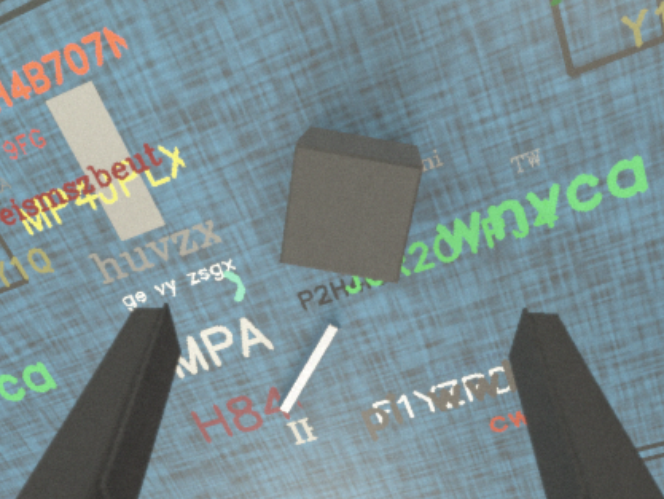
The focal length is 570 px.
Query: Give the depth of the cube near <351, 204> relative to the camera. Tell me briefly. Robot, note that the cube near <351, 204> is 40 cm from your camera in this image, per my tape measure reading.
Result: The camera is separated from the cube near <351, 204> by 40 cm.
